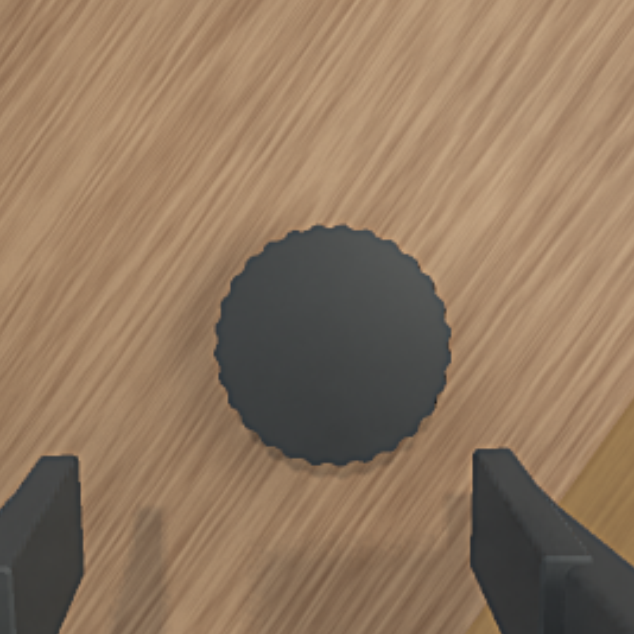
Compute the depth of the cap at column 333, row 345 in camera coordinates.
17.2 cm

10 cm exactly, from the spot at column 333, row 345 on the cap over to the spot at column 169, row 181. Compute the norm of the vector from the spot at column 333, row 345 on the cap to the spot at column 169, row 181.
10 cm

